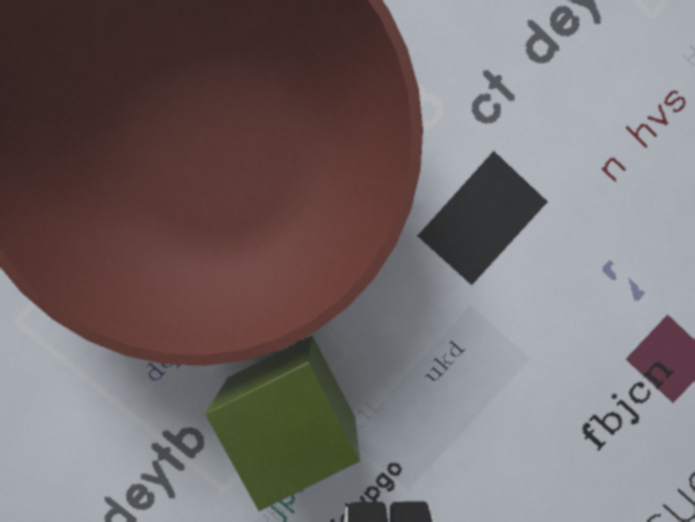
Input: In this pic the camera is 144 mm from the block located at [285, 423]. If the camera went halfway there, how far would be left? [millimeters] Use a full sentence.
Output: That comes to 72 mm.
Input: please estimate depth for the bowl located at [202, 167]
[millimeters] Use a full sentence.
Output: Seen from the camera, the bowl located at [202, 167] lies at a depth of 164 mm.
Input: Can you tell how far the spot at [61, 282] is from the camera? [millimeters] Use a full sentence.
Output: Seen from the camera, the spot at [61, 282] lies at a depth of 146 mm.
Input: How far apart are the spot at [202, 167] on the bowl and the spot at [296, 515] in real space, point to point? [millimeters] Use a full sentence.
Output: Going straight from the spot at [202, 167] on the bowl to the spot at [296, 515] covers 122 mm.
